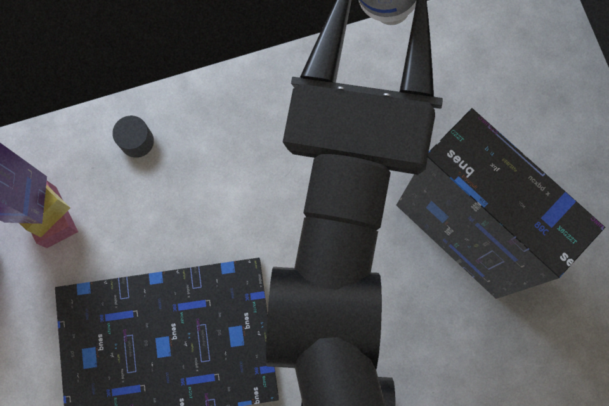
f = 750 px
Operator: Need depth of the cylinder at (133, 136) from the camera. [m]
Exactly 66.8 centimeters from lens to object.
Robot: 0.668 m.
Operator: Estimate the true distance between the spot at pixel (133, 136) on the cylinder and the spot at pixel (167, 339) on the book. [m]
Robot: 0.18 m.
